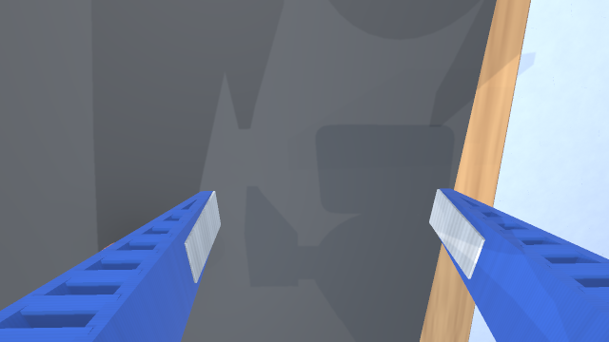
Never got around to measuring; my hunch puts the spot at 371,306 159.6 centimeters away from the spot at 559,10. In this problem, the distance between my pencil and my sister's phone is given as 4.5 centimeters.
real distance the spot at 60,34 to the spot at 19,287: 16.7 centimeters
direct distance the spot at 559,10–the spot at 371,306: 124.7 centimeters
